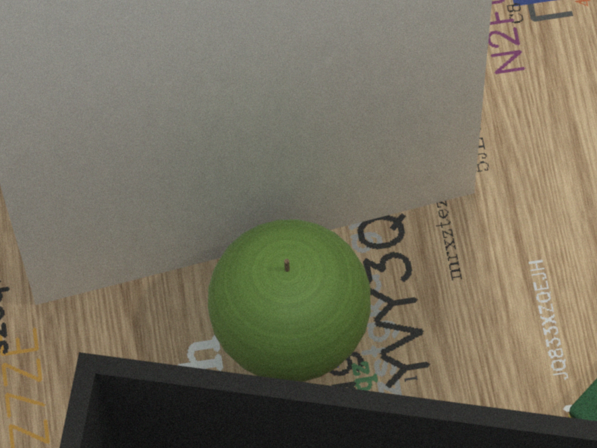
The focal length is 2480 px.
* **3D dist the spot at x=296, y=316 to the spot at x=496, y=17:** 0.245 m.
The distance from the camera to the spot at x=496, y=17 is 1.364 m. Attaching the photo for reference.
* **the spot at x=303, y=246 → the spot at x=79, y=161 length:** 0.126 m.
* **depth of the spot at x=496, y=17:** 1.364 m.
